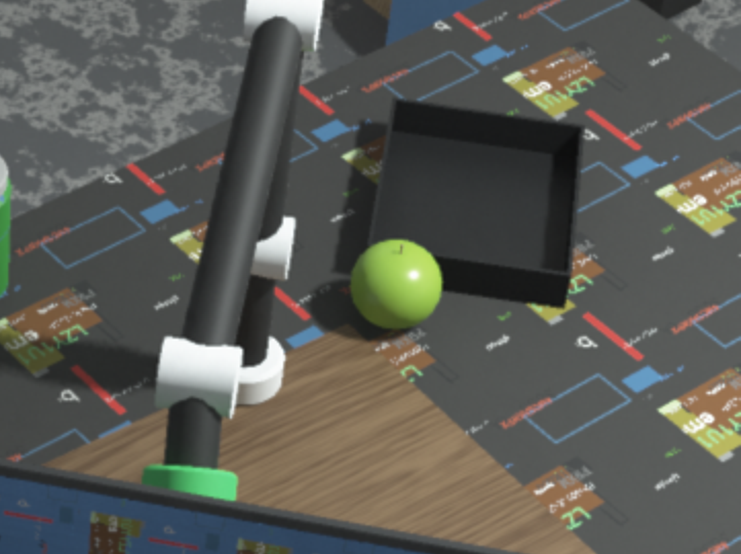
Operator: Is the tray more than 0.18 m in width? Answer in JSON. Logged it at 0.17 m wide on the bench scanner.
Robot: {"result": false}
